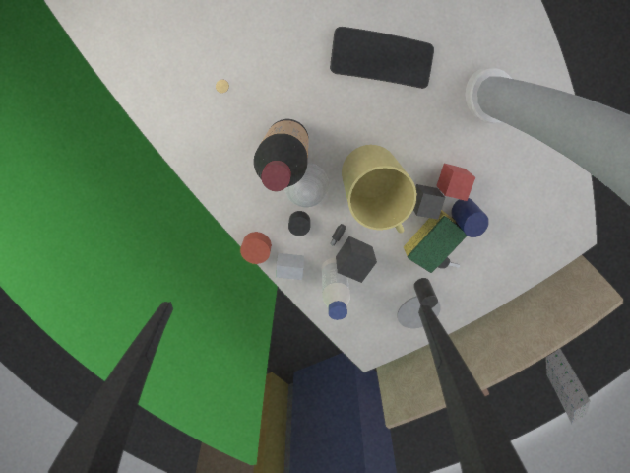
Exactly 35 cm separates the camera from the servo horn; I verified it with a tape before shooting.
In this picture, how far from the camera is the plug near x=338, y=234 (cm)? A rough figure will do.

54

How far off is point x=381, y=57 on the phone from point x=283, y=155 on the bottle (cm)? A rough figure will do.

22

